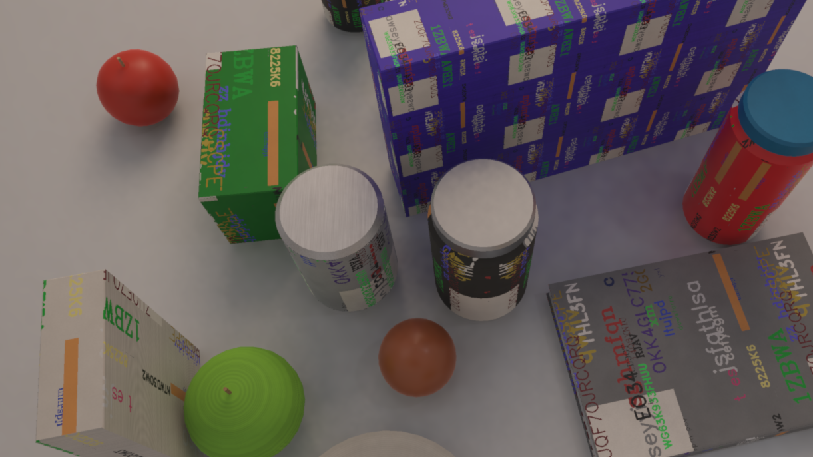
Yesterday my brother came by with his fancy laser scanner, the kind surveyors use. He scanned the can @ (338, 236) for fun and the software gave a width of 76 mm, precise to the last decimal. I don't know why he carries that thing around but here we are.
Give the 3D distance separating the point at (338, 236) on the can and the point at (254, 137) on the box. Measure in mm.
138 mm

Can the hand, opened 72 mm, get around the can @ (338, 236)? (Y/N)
N

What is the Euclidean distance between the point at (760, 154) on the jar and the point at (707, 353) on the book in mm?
167 mm

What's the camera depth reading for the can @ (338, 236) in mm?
535 mm

